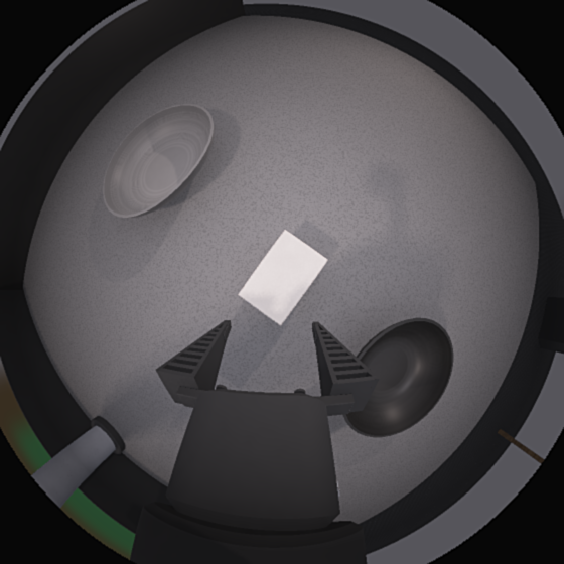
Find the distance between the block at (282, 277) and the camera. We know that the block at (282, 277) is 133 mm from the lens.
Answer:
133 mm from the camera.
